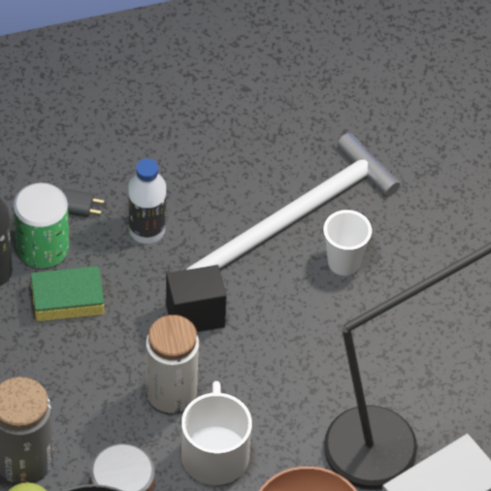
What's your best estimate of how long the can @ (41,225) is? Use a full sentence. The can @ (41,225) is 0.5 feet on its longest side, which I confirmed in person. The span of the can @ (41,225) along its longest direction is 0.5 feet.
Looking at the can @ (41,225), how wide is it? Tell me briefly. The can @ (41,225) has a width of 0.3 feet.
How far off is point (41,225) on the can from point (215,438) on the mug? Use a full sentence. Taking depth into account, point (215,438) on the mug and point (41,225) on the can are 1.6 feet apart.
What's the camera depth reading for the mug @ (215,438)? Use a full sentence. In camera coordinates, the mug @ (215,438) has a depth of 16.2 feet.
